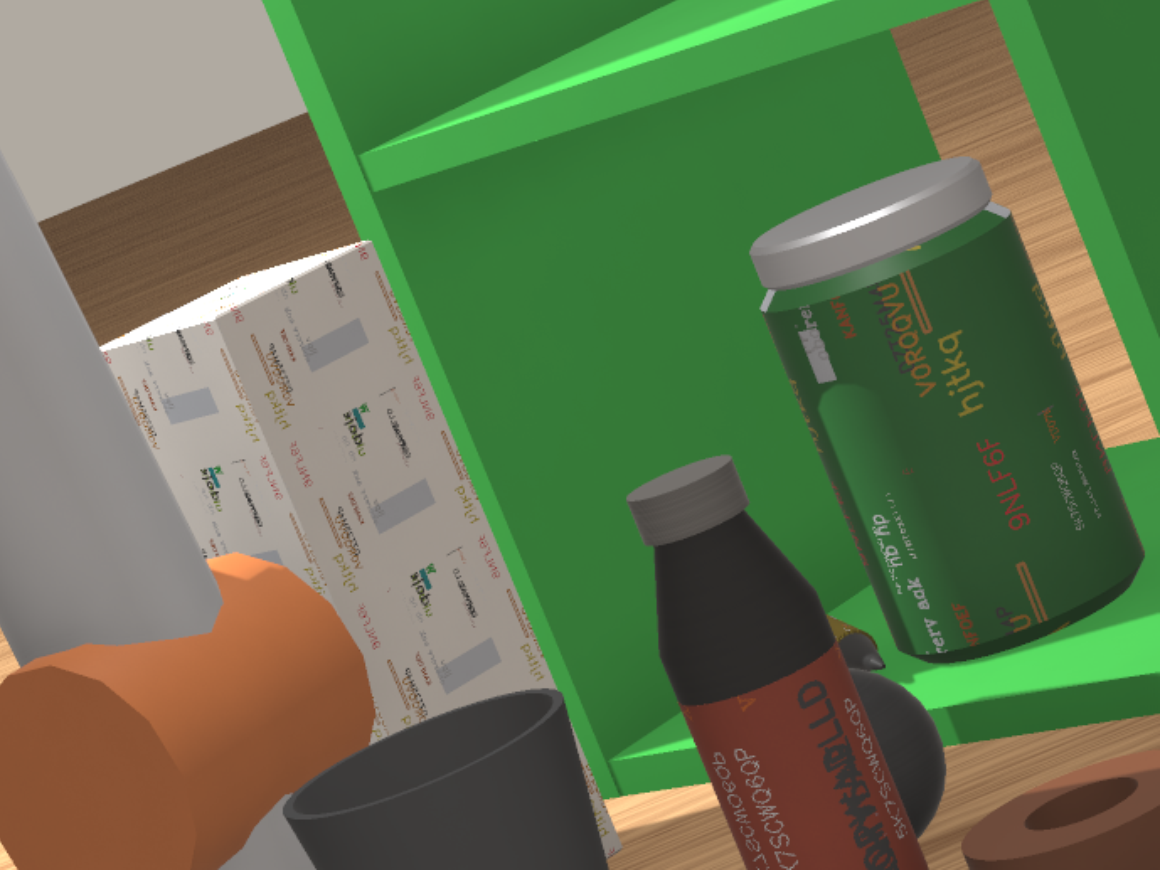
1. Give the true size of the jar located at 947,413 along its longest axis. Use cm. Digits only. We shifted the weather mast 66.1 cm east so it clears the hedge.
15.7
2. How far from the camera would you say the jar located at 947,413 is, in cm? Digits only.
135.8
